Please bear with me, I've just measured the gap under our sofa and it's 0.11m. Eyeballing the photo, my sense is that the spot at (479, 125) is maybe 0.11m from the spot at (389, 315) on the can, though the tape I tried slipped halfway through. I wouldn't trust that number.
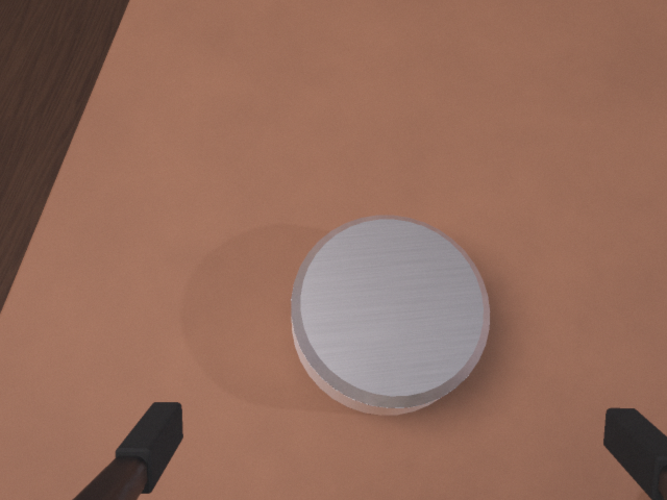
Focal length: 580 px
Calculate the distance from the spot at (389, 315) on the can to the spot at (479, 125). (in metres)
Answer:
0.14
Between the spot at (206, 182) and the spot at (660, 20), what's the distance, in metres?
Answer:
0.29
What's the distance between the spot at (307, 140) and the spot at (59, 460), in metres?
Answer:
0.19
